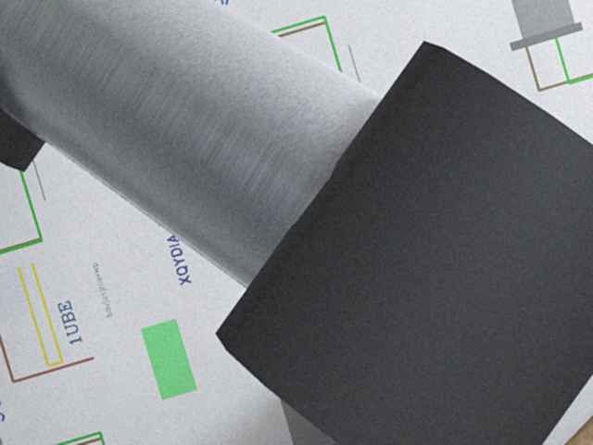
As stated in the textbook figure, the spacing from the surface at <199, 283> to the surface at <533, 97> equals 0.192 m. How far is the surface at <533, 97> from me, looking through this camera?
0.987 m
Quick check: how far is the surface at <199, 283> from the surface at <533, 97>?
0.192 m
